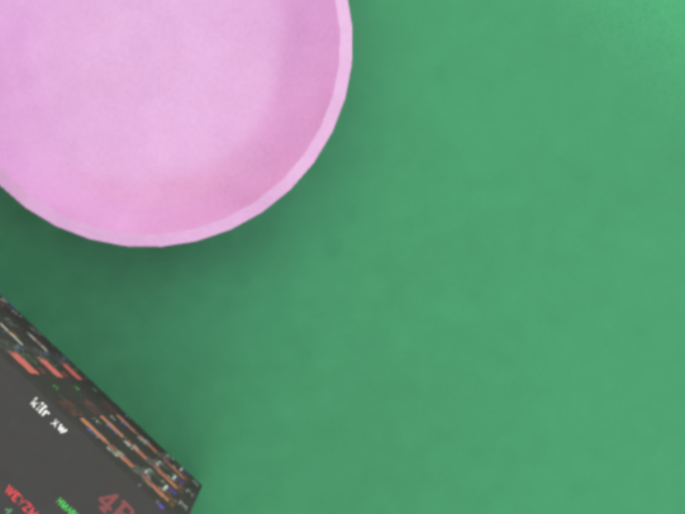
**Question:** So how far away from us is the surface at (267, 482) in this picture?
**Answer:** 22.8 inches

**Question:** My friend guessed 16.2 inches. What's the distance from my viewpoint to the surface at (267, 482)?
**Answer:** 22.8 inches

